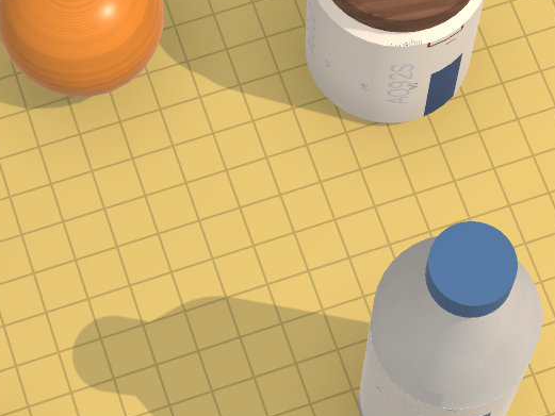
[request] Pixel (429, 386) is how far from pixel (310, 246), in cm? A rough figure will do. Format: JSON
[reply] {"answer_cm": 17}
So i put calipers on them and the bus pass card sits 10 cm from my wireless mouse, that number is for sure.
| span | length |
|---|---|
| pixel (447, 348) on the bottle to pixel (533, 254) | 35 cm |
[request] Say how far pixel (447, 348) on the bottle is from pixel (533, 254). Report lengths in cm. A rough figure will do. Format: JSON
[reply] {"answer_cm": 35}
